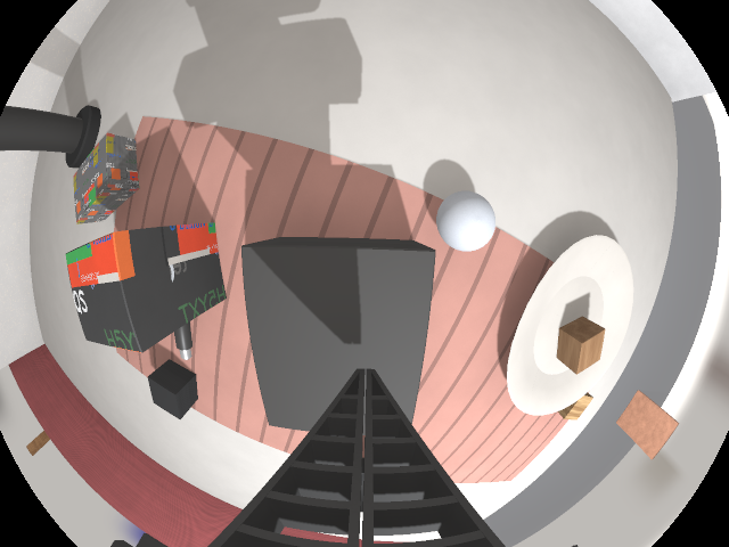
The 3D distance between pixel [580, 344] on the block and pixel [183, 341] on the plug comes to 35 cm.
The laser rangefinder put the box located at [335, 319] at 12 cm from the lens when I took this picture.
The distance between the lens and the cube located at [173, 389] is 17 cm.
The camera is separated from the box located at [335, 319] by 12 cm.
